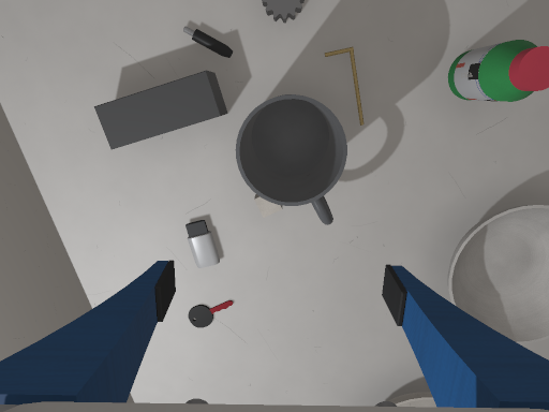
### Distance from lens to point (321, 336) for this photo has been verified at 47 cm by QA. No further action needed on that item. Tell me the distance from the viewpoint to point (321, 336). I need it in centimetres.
47 cm

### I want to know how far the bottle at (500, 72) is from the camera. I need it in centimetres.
30.5 cm

